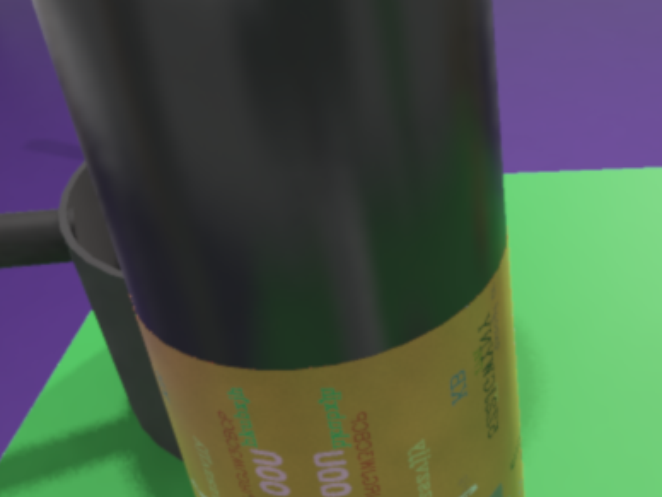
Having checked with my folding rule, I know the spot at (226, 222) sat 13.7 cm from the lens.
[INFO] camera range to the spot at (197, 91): 12.5 cm.
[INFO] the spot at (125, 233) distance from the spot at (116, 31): 3.8 cm.
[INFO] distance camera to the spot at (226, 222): 13.7 cm.
